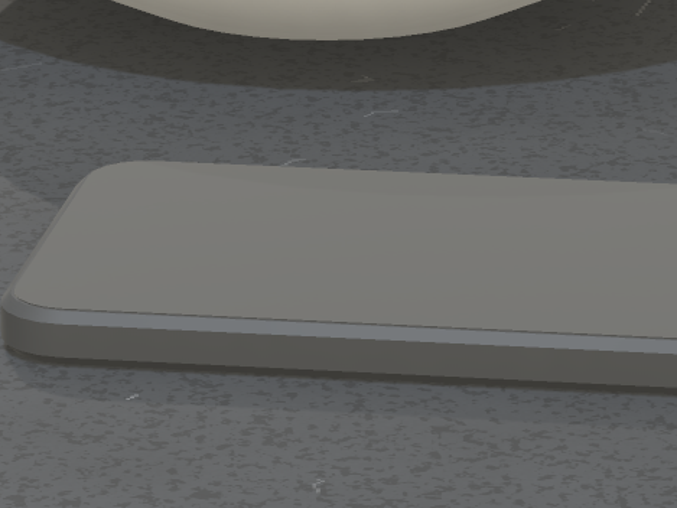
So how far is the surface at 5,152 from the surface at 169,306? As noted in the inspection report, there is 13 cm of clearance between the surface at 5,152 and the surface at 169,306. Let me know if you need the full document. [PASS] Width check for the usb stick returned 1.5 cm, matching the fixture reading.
13 cm

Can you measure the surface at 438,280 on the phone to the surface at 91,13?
~22 cm

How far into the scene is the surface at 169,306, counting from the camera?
~111.9 cm

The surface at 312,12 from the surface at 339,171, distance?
~9.9 cm

